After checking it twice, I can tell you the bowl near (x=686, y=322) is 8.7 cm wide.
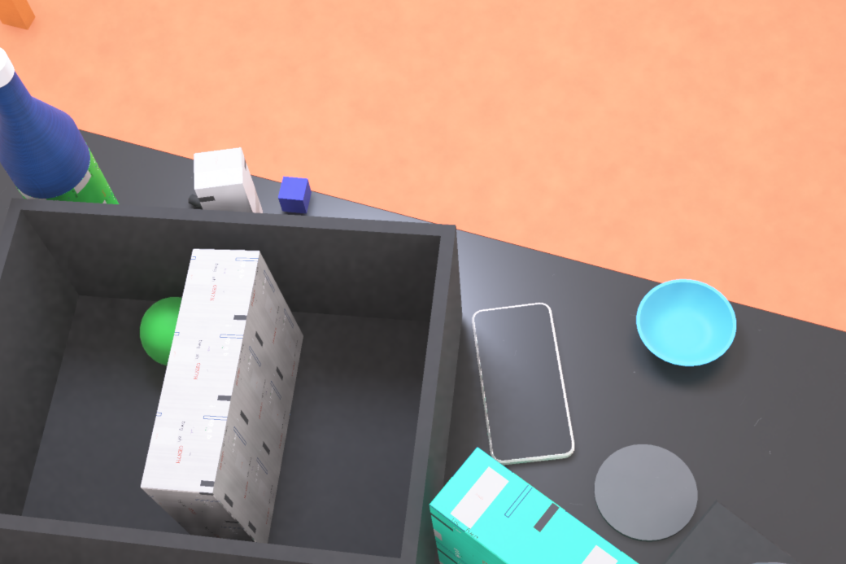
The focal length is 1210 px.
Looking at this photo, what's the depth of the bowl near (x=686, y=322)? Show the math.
Real span ≈ 8.7 cm (as stated)
Edge pixels: (637, 322), (735, 322)
Span in pixels = 735 − 637 = 98 px
Depth = focal length × real span ÷ span in pixels = 1210 × 8.7 ÷ 98 = 107.4 cm
